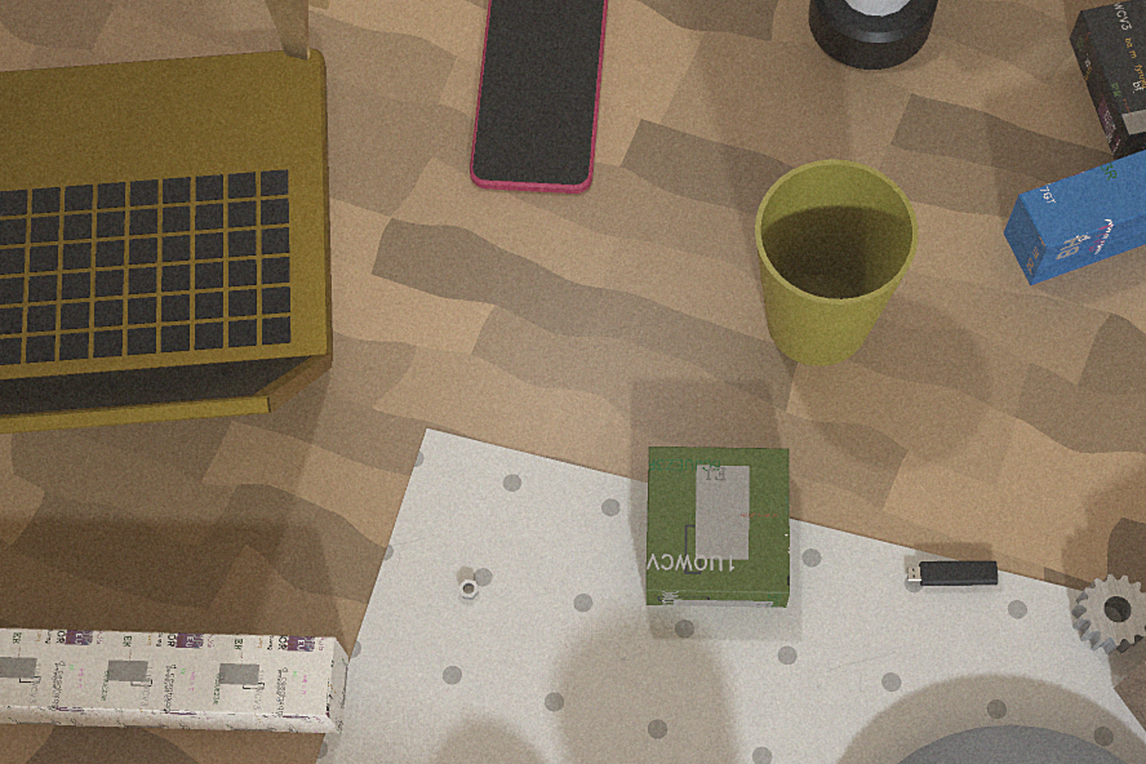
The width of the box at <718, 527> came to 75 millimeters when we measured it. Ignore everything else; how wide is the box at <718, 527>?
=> 75 millimeters
